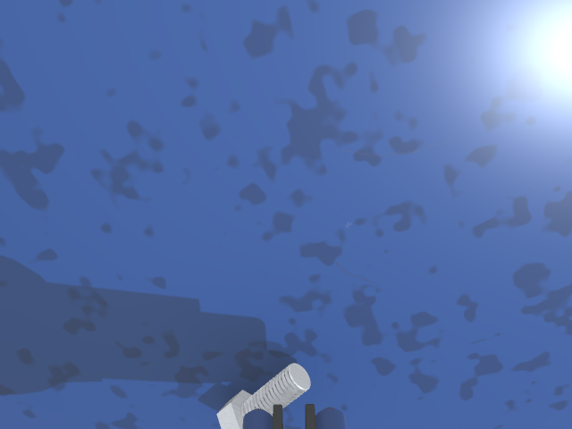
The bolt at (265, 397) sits 13 centimetres from the camera.
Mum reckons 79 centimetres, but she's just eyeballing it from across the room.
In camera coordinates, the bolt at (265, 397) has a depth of 13 centimetres.
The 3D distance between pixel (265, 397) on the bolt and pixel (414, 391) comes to 4 centimetres.
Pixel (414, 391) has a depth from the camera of 14 centimetres.
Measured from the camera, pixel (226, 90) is 9 centimetres away.
